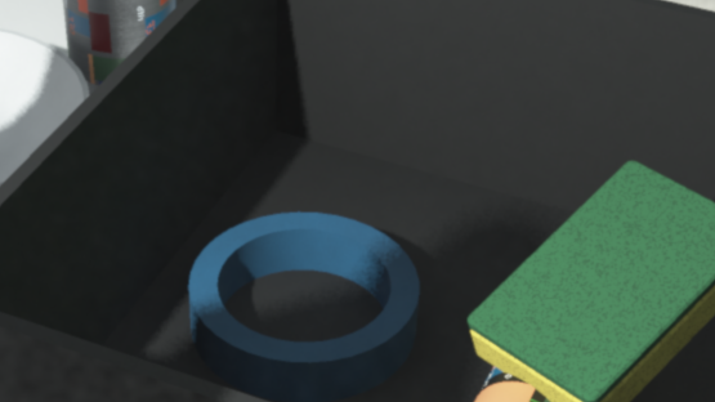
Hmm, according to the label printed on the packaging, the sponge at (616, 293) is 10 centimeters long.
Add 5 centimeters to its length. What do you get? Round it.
15 centimeters.
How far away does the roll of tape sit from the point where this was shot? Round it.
63 centimeters.
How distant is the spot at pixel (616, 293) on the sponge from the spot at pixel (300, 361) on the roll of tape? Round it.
13 centimeters.
